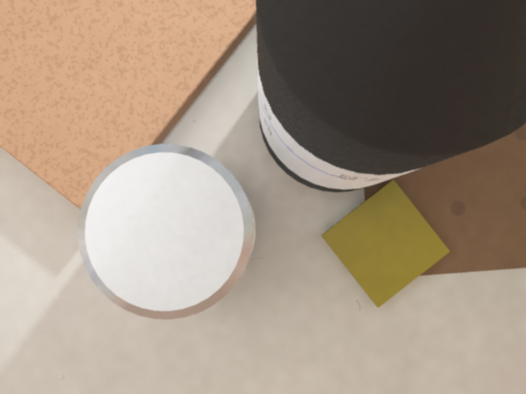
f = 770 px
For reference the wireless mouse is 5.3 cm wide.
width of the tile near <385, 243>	5 cm
